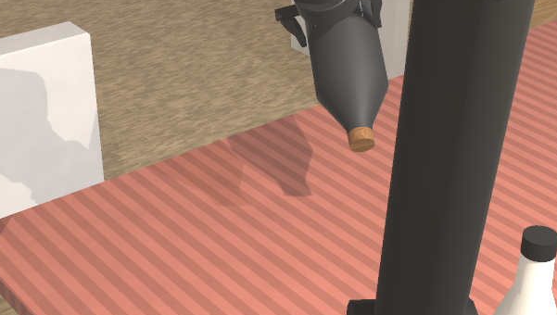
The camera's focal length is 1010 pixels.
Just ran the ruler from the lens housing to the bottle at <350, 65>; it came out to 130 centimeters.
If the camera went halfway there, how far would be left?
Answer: 65 centimeters
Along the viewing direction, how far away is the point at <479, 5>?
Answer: 59.2 centimeters
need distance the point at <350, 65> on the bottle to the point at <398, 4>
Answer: 207.6 centimeters
